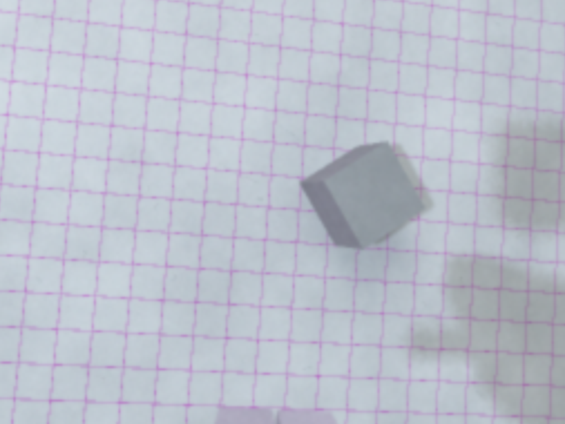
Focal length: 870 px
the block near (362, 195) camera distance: 38.2 cm
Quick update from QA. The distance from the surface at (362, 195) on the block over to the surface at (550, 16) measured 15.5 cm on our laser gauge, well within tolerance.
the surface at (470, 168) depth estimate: 44.3 cm
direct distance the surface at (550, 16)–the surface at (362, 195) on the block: 15.5 cm
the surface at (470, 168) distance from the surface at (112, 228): 18 cm
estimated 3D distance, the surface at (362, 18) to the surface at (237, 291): 14.5 cm
